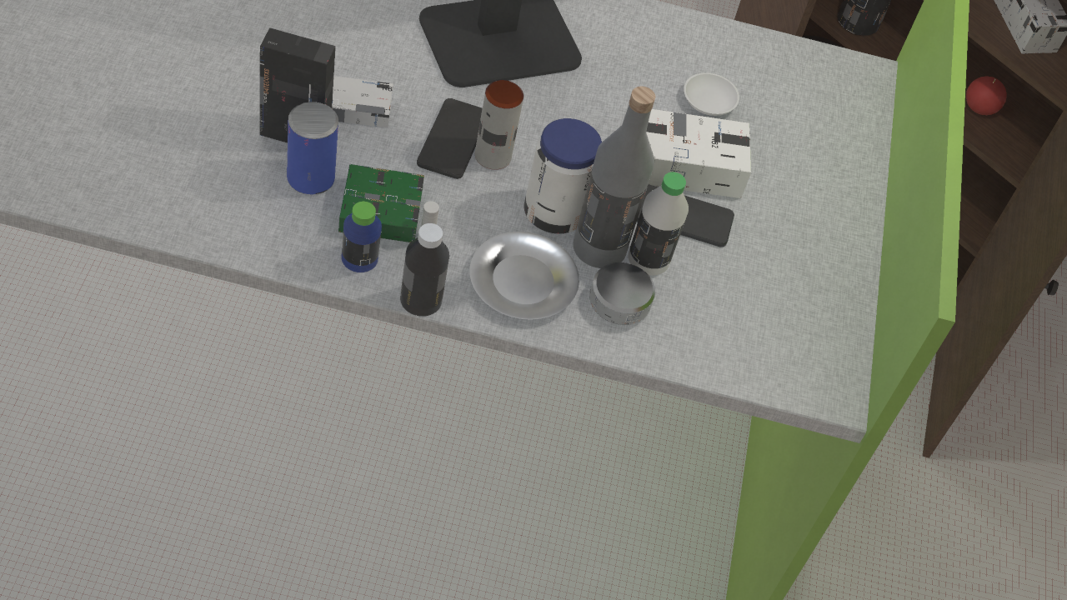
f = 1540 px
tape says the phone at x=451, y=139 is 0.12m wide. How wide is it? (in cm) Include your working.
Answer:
Real size = 12.0 cm (from the question)
There's nothing to calculate: the width is 12.0 cm.
